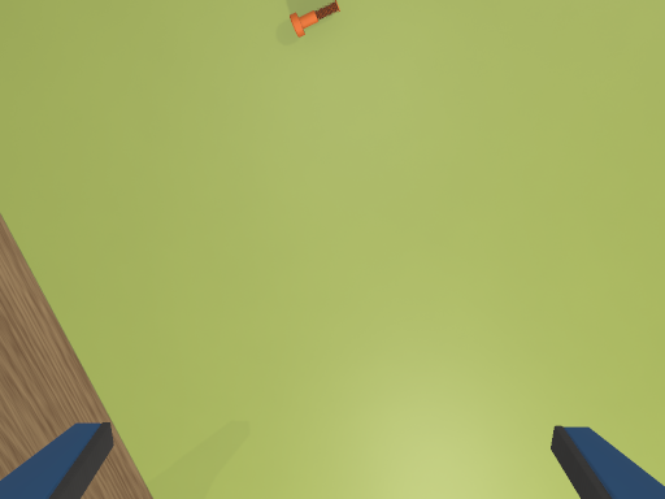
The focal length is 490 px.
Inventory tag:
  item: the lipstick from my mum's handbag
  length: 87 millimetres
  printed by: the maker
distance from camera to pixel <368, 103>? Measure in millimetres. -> About 219 millimetres
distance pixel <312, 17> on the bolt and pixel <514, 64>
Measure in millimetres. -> About 90 millimetres
